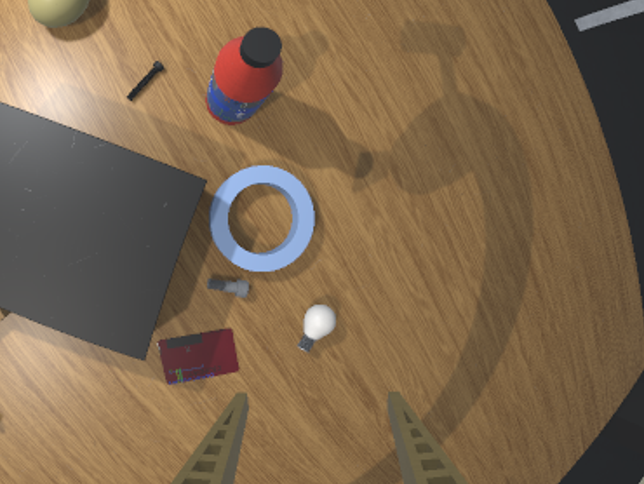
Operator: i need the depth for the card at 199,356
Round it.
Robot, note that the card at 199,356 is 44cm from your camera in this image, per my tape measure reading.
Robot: 44cm
